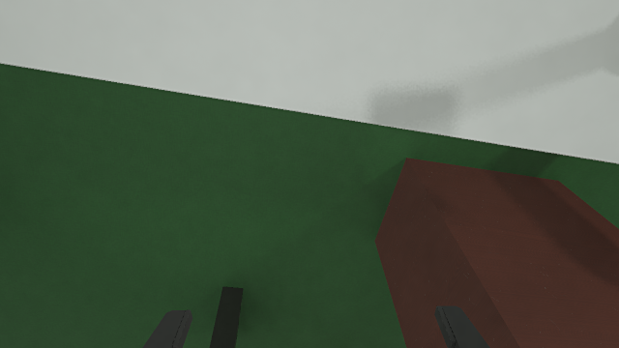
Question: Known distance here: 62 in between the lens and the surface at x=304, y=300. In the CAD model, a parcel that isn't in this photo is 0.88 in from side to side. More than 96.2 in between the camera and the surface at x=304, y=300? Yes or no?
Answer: No

